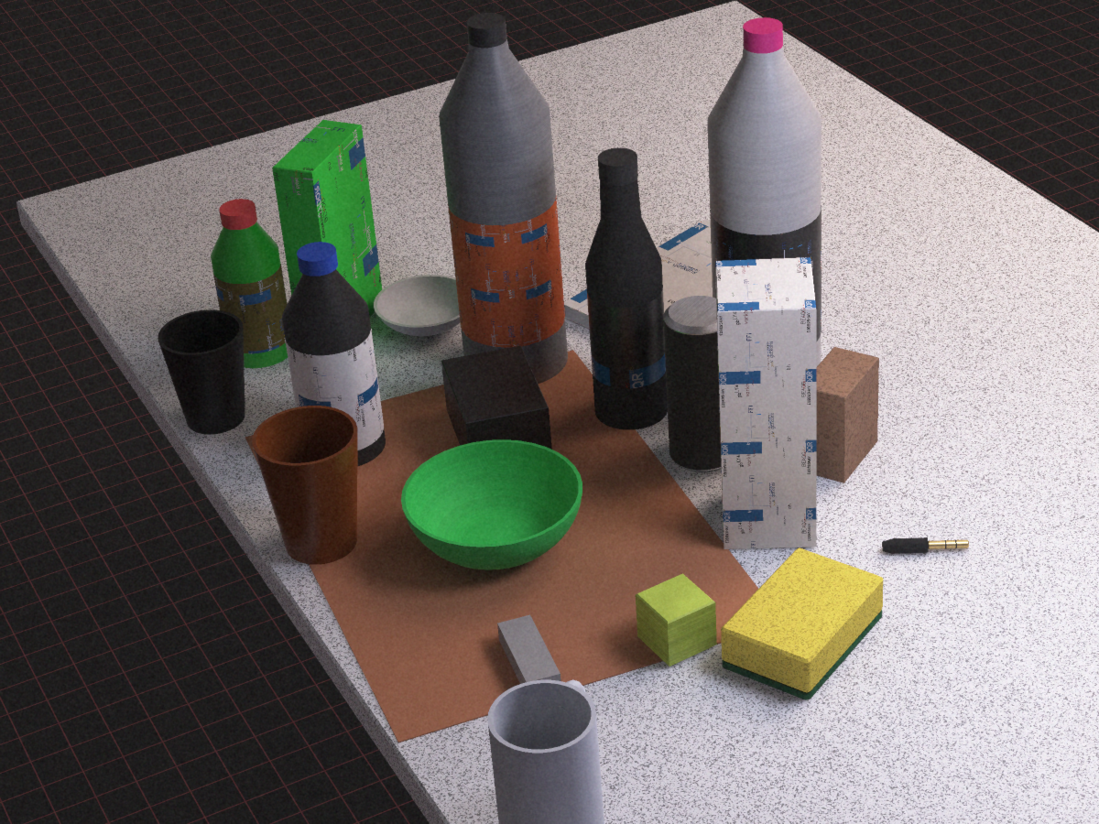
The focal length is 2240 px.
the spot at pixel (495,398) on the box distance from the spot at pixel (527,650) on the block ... 0.9 feet.
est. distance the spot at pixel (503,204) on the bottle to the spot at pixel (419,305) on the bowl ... 0.8 feet.
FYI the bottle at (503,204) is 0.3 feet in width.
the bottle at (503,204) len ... 1 foot.
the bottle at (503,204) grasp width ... 0.3 feet.
